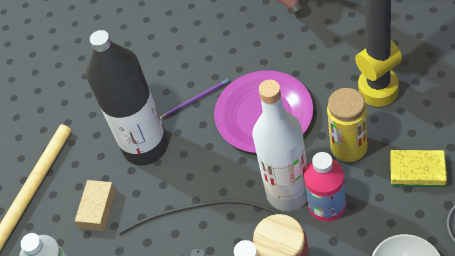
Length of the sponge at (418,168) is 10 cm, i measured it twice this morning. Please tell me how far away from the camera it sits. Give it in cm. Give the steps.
Real size = 10.0 cm, as given
Endpoints: (390, 168), (445, 168)
Apparent size = 445 − 390 = 55 px
Focal length ≈ 810 px
Distance from the camera = focal length × real size ÷ apparent size = 810 × 10.0 ÷ 55 = 147.3 cm
